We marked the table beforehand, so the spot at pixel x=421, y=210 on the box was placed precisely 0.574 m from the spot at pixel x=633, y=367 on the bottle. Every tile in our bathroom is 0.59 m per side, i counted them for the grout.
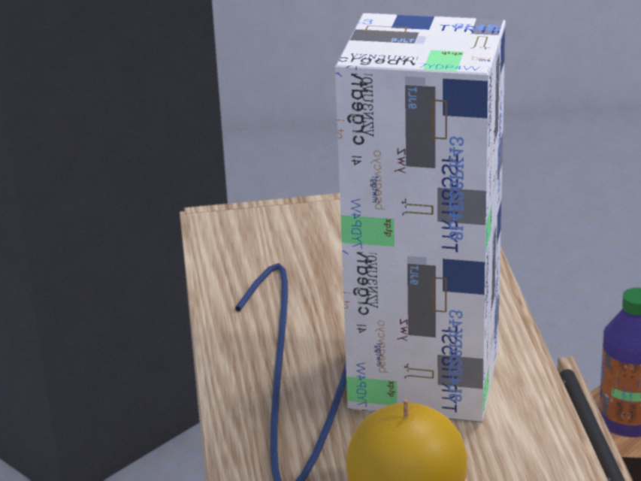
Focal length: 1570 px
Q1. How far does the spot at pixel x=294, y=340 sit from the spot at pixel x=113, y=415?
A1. 1.528 m

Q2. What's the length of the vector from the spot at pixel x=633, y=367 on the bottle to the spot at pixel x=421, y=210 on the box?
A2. 0.574 m

